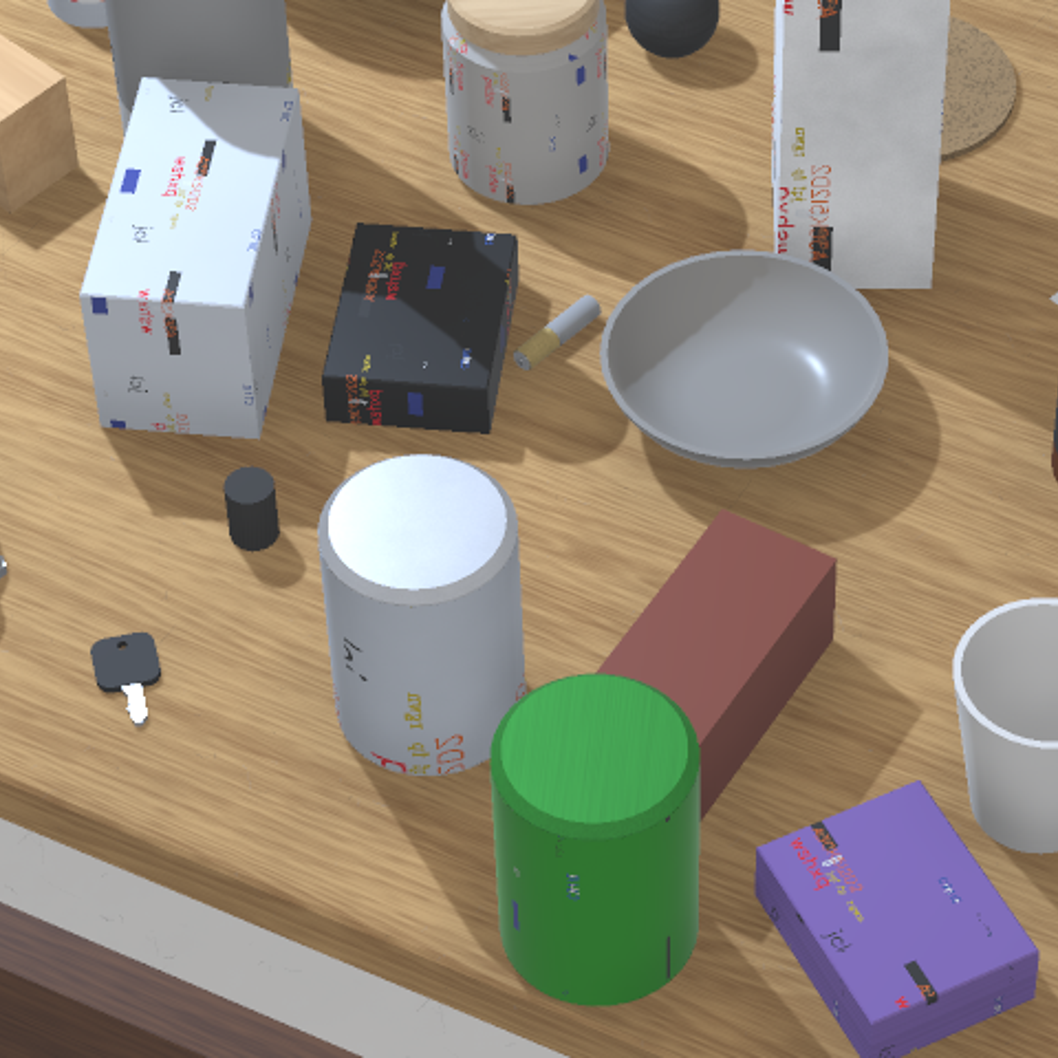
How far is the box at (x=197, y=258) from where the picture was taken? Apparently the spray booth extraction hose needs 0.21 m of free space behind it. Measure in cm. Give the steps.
True span ≈ 15.1 cm
Opposite edges: (155, 429), (237, 84)
Span in pixels = √((237 − 155)² + (429 − 84)²) = 355 px
Focal length ≈ 3990 px
Depth = focal length × true span / span in pixels = 3990 × 15.1 / 355 = 169.7 cm
